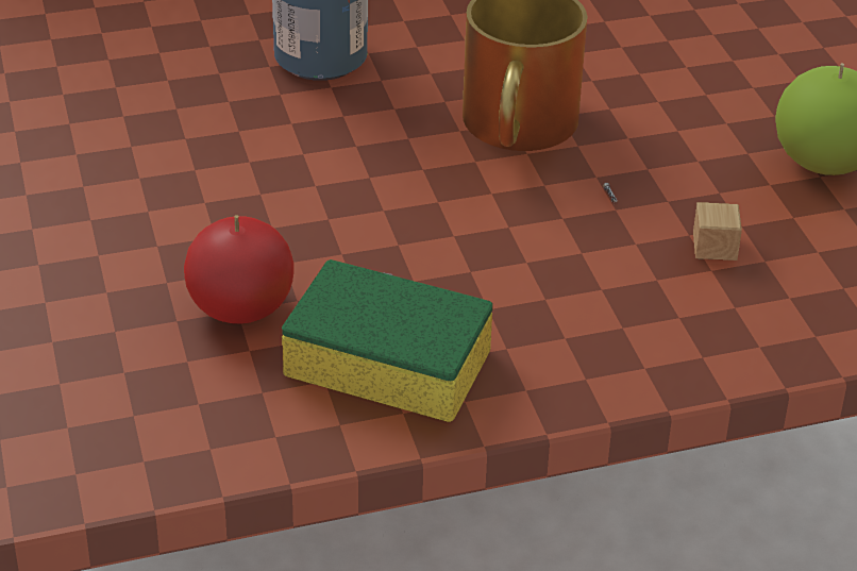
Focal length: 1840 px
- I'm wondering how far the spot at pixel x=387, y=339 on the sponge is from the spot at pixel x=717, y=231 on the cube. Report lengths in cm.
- 23.2cm
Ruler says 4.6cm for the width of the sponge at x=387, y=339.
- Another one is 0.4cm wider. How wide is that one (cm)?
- 5cm
